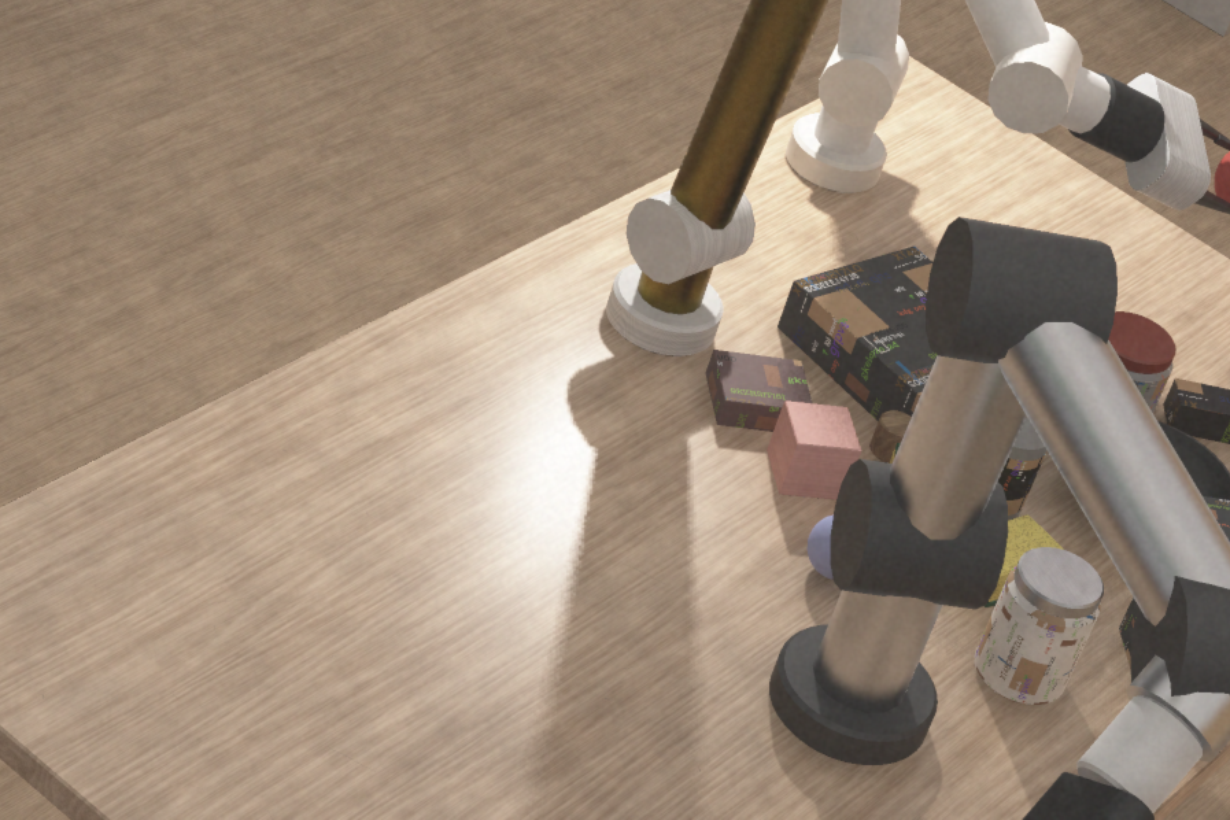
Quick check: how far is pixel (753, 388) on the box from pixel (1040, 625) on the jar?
0.4 m
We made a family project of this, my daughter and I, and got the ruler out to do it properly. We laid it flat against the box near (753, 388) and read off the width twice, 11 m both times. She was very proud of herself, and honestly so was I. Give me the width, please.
That 11 m doesn't fit this picture. I'd estimate 0.09 m.
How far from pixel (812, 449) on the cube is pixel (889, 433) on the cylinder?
0.12 m
